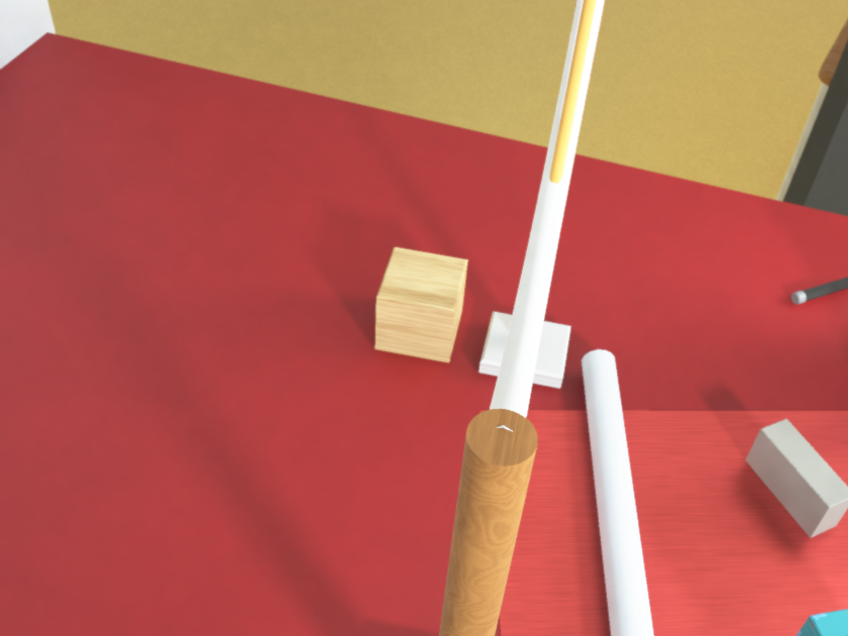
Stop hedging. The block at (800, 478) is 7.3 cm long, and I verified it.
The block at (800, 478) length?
7.3 cm
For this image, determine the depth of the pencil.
about 75.7 cm
